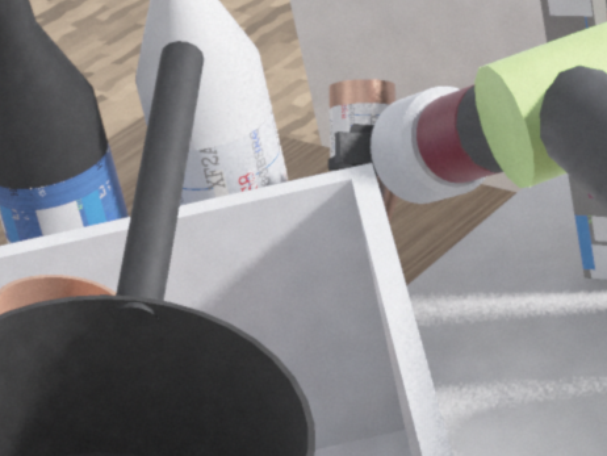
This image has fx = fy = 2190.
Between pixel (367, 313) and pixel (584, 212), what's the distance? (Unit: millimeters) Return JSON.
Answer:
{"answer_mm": 192}
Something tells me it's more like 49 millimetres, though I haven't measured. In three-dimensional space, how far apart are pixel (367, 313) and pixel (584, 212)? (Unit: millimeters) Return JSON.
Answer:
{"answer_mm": 192}
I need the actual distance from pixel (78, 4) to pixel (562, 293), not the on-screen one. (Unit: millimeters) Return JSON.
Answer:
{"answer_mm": 2354}
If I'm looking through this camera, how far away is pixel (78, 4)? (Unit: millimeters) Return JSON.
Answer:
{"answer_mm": 3619}
